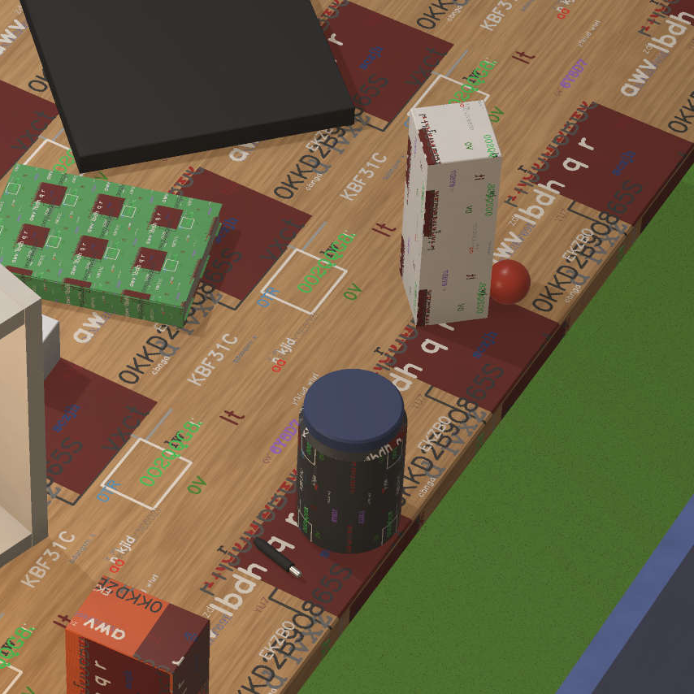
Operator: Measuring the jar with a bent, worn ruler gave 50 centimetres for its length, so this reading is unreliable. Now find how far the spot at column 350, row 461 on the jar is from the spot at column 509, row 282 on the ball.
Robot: 33 centimetres
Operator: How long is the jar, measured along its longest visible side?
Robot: 16 centimetres
